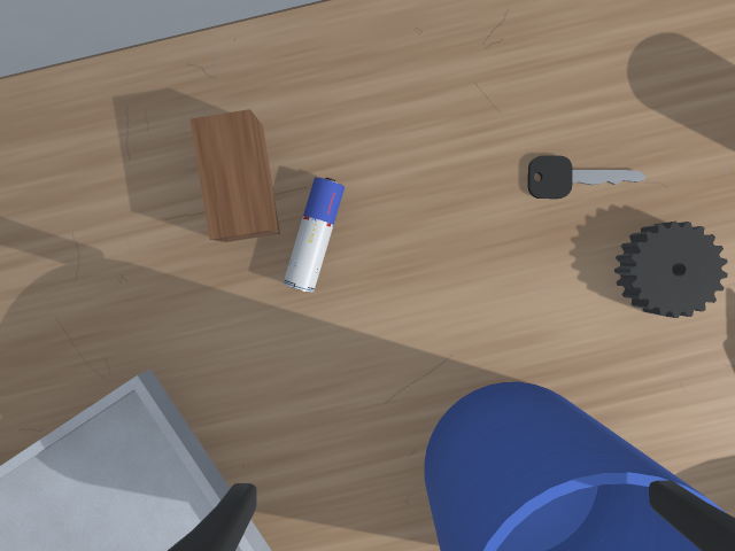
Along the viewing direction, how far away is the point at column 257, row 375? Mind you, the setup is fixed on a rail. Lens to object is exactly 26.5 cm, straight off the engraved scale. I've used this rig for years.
26.5 cm.
